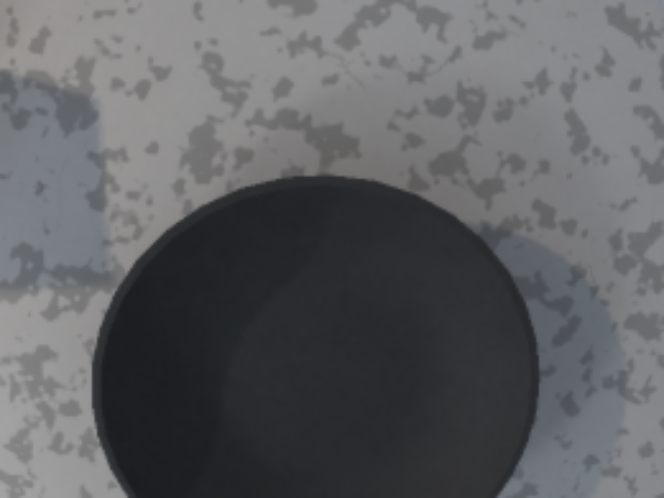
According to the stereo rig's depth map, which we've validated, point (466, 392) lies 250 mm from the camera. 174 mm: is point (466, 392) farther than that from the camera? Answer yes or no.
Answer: Yes.
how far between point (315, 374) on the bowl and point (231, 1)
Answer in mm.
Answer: 139 mm.
